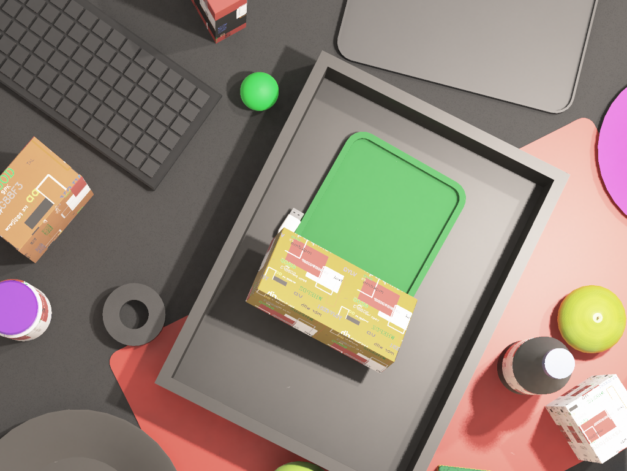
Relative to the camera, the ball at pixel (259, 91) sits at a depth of 2.09m.
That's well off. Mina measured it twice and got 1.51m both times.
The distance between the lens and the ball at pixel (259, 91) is 1.51m.
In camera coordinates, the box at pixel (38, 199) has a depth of 1.4m.
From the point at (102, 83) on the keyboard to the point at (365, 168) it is 0.22m.
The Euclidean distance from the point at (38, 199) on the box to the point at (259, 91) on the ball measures 0.21m.
